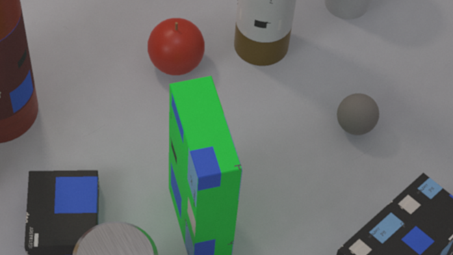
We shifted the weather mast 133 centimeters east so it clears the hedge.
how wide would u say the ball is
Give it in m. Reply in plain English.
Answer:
0.041 metres or so.
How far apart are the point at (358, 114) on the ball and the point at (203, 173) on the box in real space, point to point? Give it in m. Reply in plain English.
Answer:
I'd say 0.263 metres.
